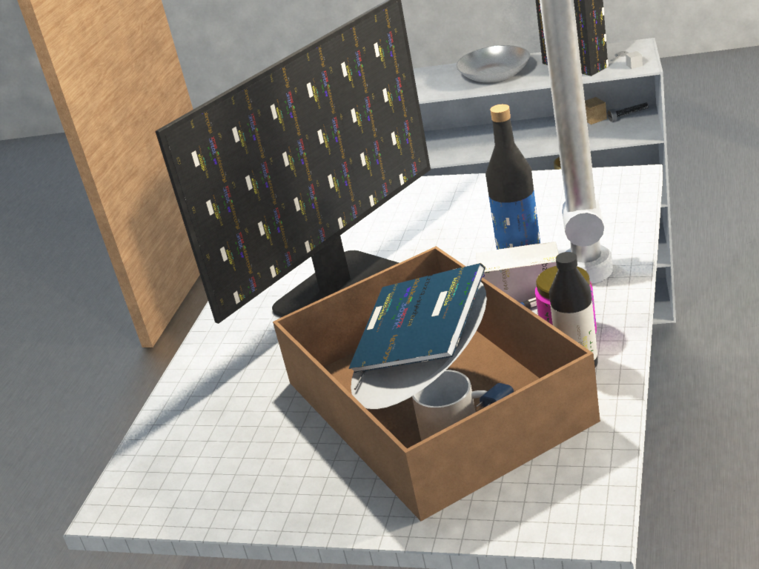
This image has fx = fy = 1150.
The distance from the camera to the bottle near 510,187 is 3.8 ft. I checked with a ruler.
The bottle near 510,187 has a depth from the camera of 3.8 ft.
